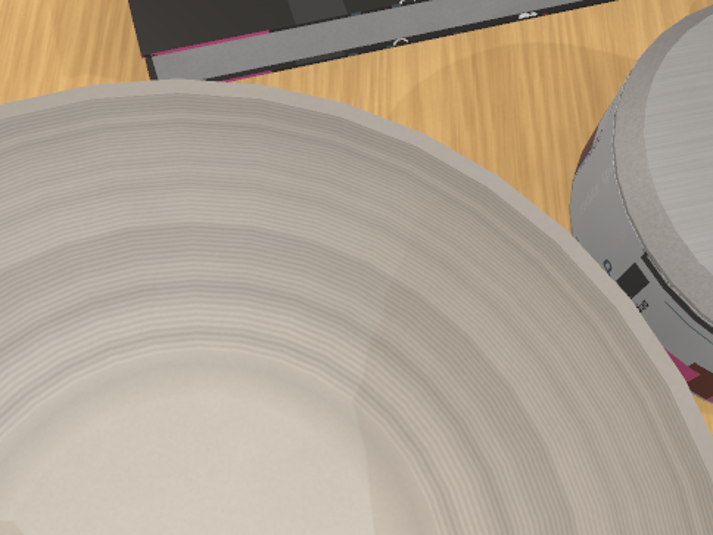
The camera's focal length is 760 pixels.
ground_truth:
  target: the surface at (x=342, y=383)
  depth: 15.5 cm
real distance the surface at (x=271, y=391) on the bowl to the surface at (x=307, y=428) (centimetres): 1
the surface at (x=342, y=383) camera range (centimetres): 15.5
